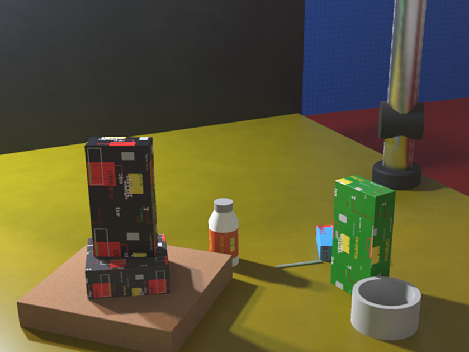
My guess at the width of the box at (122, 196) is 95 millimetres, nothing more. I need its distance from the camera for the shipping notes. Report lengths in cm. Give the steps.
Real size ≈ 9.2 cm
Endpoints: (89, 198), (155, 195)
Apparent size = sqrt((155 - 89)^2 + (198 - 195)^2) = 66 px
Focal length ≈ 750 px
Distance from the camera = focal length * real size / apparent size = 750 * 9.2 / 66 = 104.5 cm
